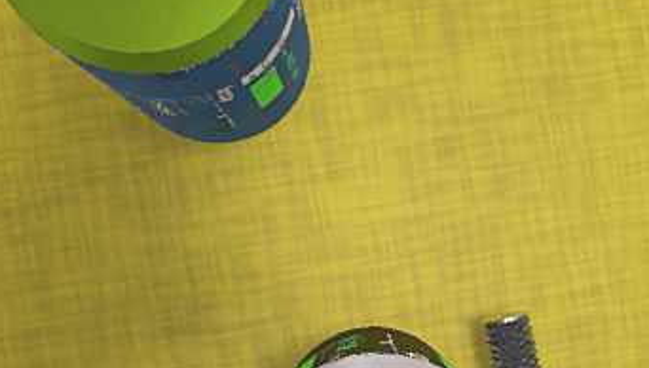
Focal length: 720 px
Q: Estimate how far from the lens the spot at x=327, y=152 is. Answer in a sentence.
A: The z-distance from the camera to the spot at x=327, y=152 is 30.6 cm.
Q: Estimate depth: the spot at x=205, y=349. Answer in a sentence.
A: The camera is separated from the spot at x=205, y=349 by 29.9 cm.
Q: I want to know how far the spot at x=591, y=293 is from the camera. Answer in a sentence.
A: The camera sees the spot at x=591, y=293 at a depth of 29.3 cm.
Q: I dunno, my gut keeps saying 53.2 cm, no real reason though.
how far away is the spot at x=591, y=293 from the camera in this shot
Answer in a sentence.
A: The distance between the lens and the spot at x=591, y=293 is 29.3 cm.
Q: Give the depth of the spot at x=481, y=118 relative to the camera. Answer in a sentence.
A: The spot at x=481, y=118 has a depth from the camera of 30.4 cm.
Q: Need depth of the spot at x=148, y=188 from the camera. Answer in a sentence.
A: The spot at x=148, y=188 sits 30.8 cm from the camera.
